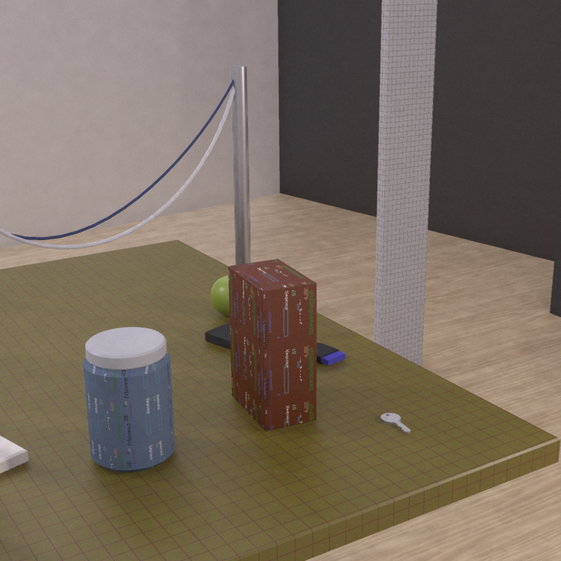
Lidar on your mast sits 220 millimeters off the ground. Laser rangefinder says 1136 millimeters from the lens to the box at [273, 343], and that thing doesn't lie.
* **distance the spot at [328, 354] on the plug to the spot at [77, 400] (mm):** 379
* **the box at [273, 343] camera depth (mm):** 1136
